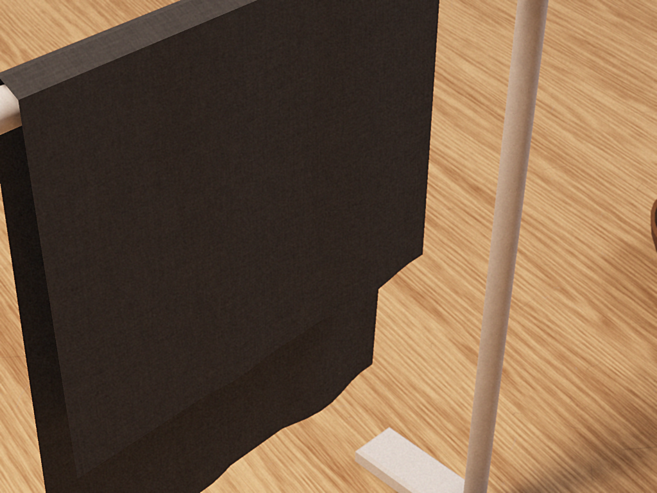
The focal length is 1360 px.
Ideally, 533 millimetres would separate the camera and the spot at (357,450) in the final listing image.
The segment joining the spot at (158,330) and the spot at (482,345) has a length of 260 millimetres.
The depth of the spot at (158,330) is 489 millimetres.
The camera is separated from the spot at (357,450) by 821 millimetres.
